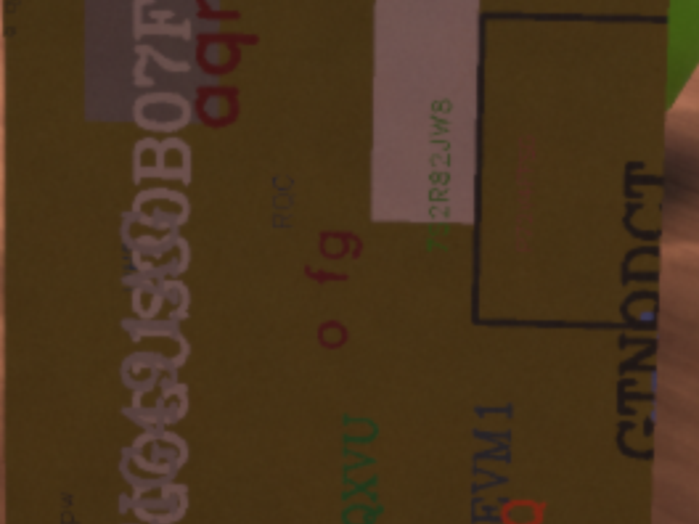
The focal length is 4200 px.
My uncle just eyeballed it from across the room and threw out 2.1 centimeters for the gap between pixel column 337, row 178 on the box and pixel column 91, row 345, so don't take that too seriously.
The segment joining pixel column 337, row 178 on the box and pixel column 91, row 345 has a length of 2.8 centimeters.
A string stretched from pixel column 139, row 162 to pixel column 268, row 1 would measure 2 centimeters.
